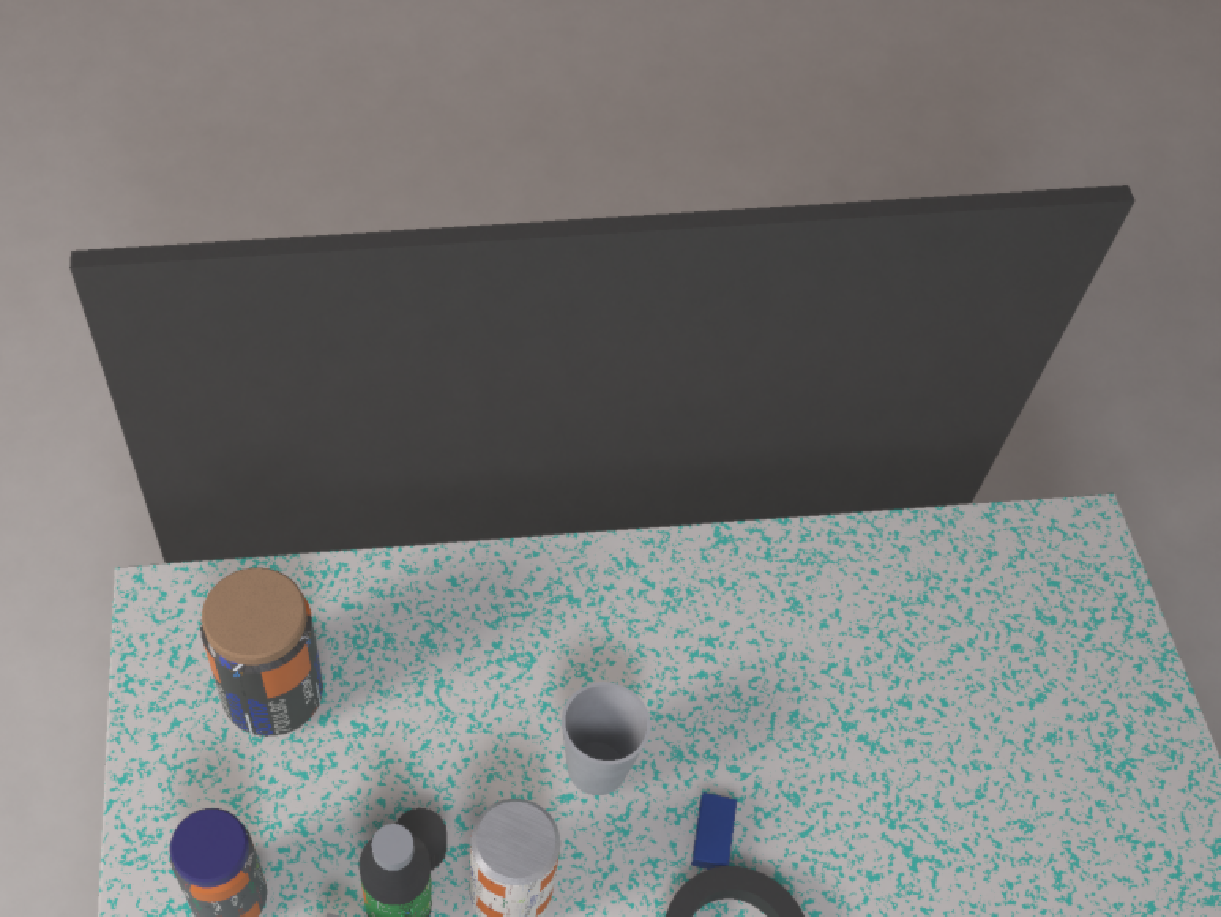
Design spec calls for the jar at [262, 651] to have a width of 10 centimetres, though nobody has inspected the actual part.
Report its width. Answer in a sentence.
The span of the jar at [262, 651] from edge to edge is 8.3 centimetres.
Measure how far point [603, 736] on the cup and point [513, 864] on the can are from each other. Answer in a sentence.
Measured in 3D, the distance from point [603, 736] on the cup to point [513, 864] on the can is 20 centimetres.
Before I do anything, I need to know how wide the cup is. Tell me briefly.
Measured across, the cup comes to 7.3 centimetres.
